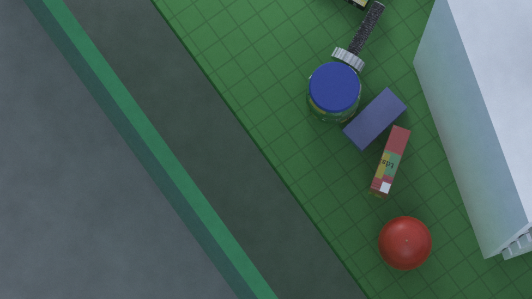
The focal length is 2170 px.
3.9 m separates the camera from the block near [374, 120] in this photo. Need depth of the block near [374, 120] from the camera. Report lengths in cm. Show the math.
Depth ≈ 390.0 cm (as stated)
So the depth is 390.0 cm.
